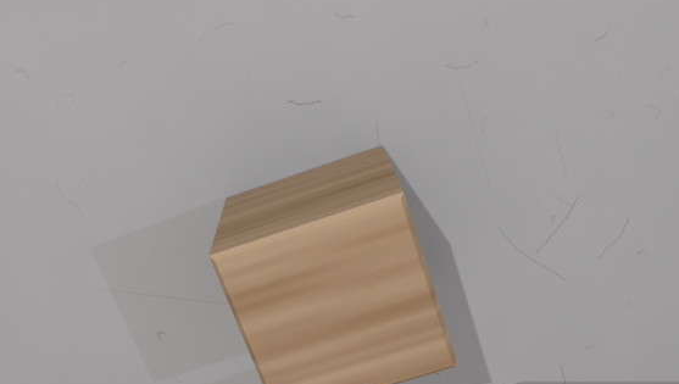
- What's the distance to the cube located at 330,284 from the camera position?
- Maybe 152 millimeters.
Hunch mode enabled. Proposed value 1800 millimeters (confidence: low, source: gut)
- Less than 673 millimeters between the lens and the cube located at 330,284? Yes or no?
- yes
